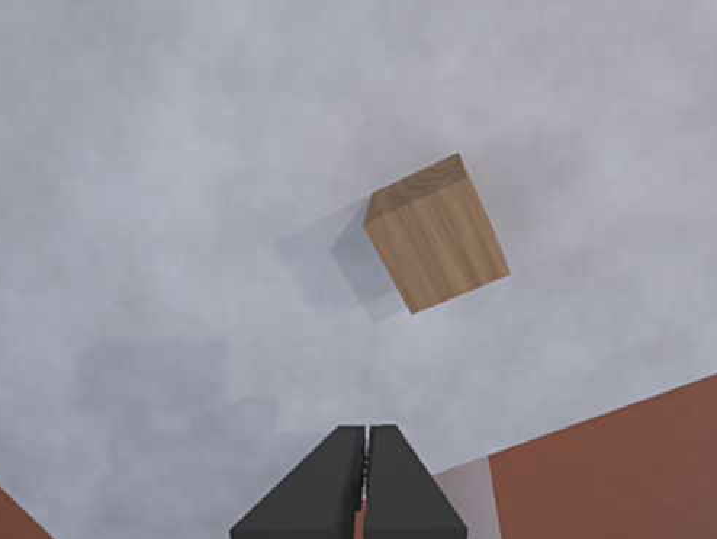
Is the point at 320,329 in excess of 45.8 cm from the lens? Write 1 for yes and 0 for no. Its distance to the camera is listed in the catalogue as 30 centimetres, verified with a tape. 0
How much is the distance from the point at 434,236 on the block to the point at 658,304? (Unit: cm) ~14.7 cm
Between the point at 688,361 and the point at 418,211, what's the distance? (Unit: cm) ~19.5 cm
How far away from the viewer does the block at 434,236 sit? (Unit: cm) ~21.6 cm
